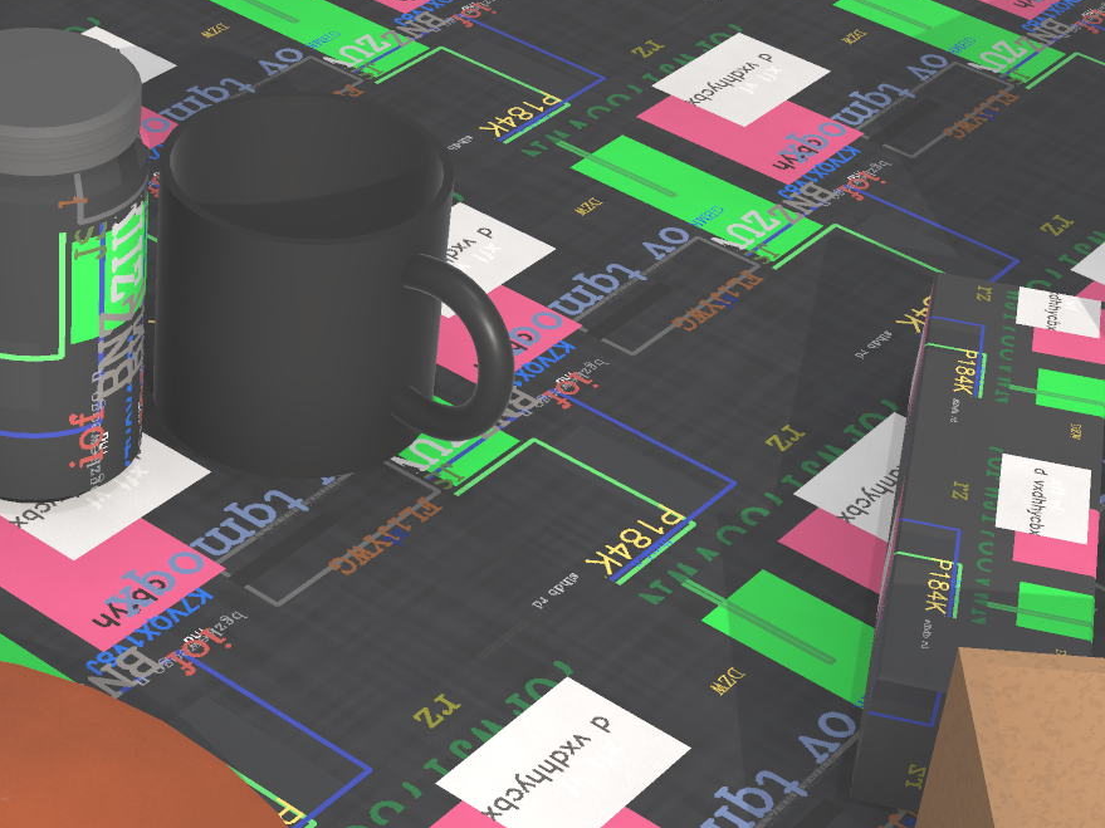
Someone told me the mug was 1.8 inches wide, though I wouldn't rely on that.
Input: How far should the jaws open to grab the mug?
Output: 3.6 inches.
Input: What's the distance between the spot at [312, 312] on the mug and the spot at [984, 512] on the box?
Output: 7.3 inches.
